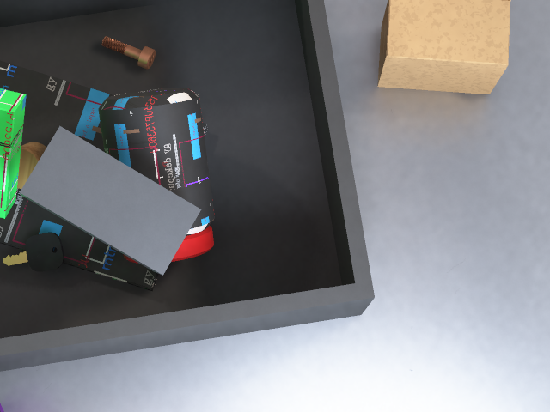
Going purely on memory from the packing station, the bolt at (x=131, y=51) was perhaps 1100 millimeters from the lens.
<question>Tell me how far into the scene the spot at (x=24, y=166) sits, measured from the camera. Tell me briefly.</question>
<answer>Depth: 769 millimeters.</answer>
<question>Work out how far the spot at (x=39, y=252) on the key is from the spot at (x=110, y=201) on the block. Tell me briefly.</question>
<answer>Approximately 144 millimeters.</answer>
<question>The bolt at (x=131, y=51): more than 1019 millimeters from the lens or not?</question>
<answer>no</answer>
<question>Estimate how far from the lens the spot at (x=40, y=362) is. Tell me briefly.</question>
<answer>767 millimeters, roughly.</answer>
